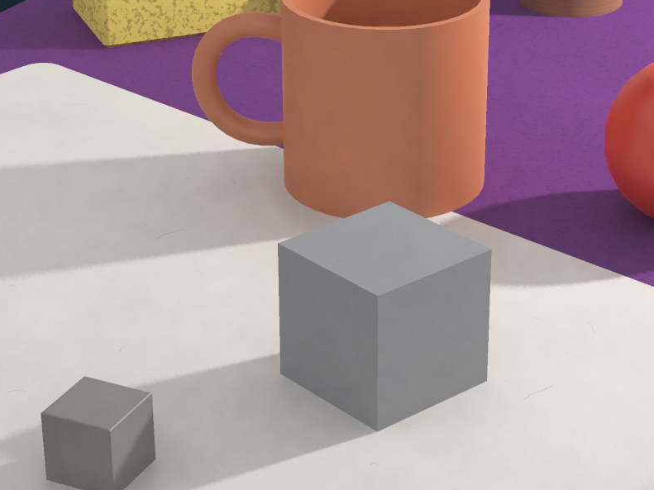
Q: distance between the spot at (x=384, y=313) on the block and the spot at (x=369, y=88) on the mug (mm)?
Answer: Taking depth into account, the spot at (x=384, y=313) on the block and the spot at (x=369, y=88) on the mug are 155 mm apart.
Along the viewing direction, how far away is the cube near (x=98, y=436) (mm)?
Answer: The camera depth at the cube near (x=98, y=436) is 584 mm.
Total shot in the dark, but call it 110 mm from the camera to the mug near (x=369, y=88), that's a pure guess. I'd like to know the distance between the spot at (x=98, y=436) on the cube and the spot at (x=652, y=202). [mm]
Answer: The Euclidean distance from the spot at (x=98, y=436) on the cube to the spot at (x=652, y=202) measures 258 mm.
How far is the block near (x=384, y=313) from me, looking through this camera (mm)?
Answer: The distance from the camera to the block near (x=384, y=313) is 608 mm.
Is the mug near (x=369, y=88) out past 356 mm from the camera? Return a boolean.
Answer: true
